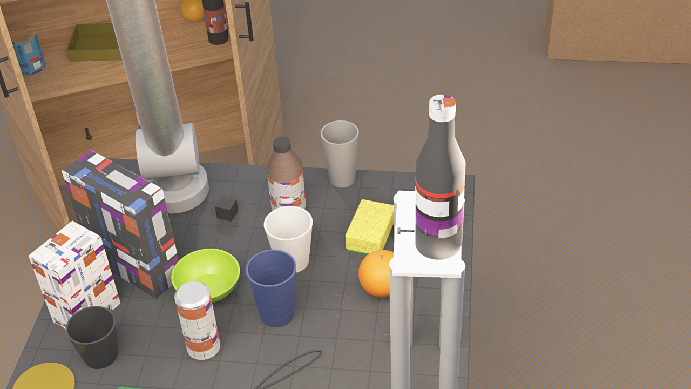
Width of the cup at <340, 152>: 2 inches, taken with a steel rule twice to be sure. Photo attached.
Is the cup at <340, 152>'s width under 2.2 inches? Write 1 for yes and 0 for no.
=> 1
